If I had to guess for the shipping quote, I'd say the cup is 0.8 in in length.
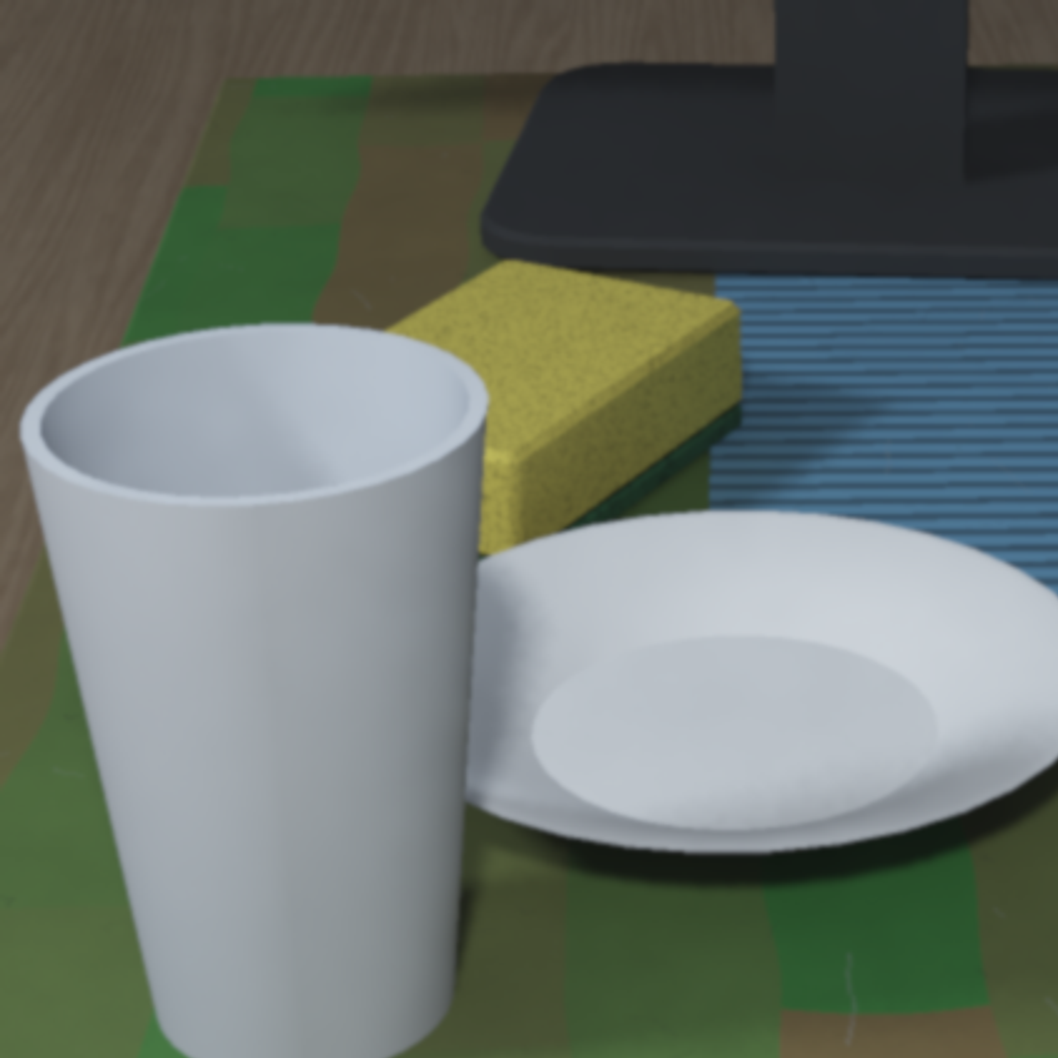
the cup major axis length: 5.1 in
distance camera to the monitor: 37.5 in
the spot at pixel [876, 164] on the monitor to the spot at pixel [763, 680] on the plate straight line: 11.9 in
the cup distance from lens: 20.6 in
